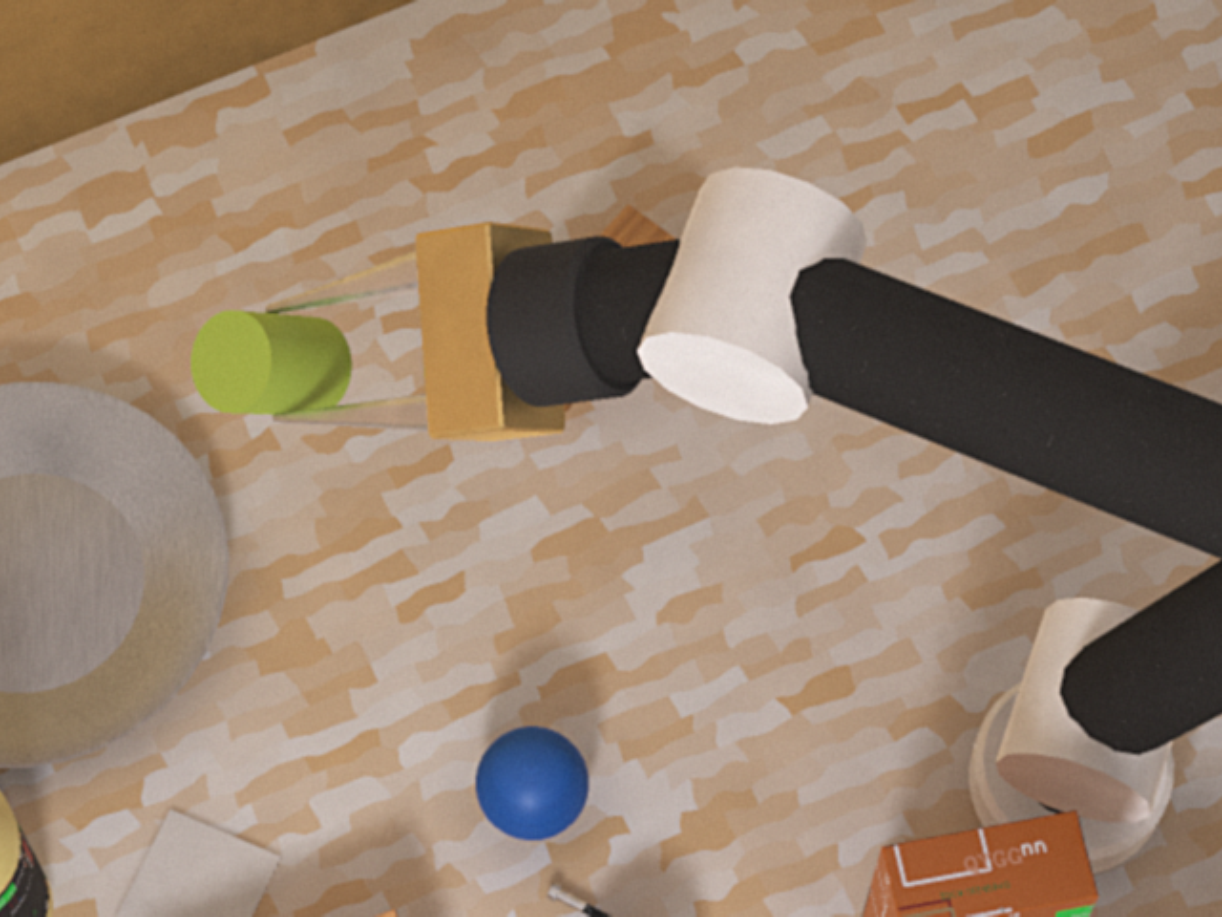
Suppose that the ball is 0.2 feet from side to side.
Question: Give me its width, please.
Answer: The physical width of the ball comes out to 0.2 feet.

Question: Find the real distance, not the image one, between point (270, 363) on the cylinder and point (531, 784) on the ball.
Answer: The straight-line distance between point (270, 363) on the cylinder and point (531, 784) on the ball is 0.9 feet.

